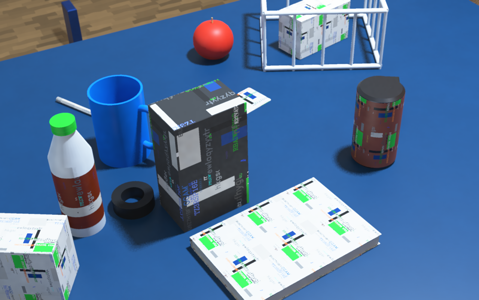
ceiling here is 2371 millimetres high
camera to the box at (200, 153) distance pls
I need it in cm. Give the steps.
Actual size ~ 18.0 cm
Opposite edges: (194, 87), (212, 219)
Apparent size = sqrt((212 - 194)**2 + (219 - 87)**2) = 133 px
Focal length ~ 690 px
Distance from the camera = focal length * actual size / apparent size = 690 * 18.0 / 133 = 93.4 cm
